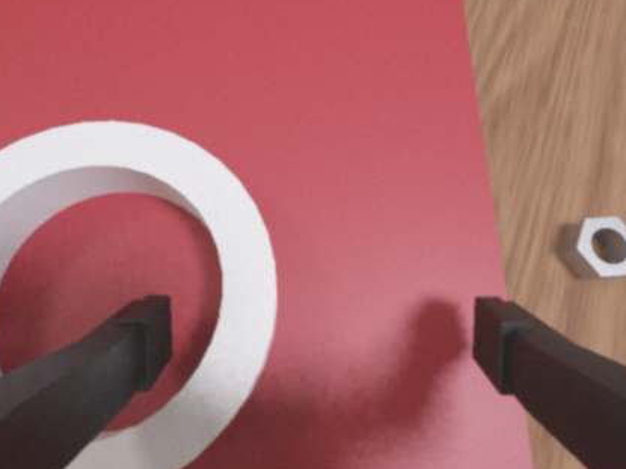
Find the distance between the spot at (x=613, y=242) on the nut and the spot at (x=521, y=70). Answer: 7.4 cm
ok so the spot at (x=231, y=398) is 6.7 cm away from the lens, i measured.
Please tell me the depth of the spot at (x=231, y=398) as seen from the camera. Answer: 6.7 cm
